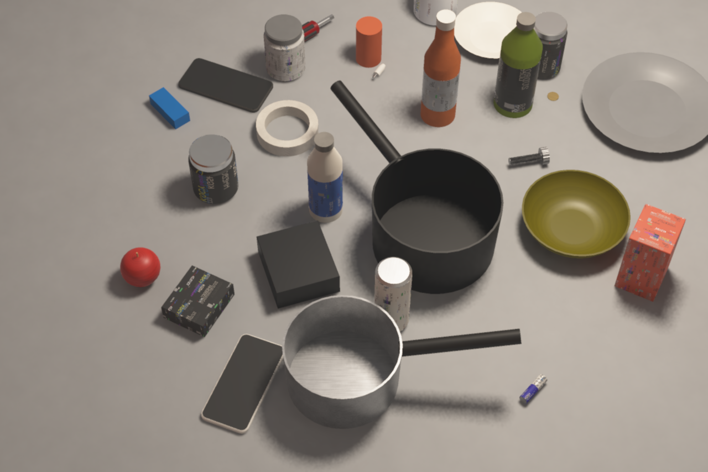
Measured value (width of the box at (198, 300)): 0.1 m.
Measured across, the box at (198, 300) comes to 0.1 m.
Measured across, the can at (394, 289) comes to 0.06 m.
